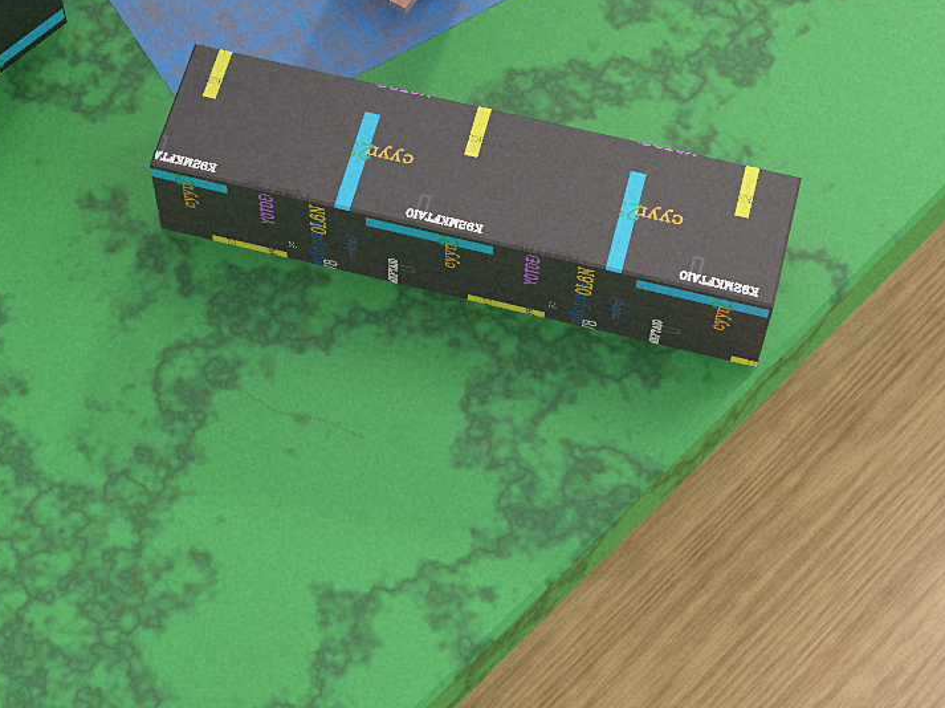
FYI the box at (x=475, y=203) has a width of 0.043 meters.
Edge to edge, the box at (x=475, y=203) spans 0.043 meters.
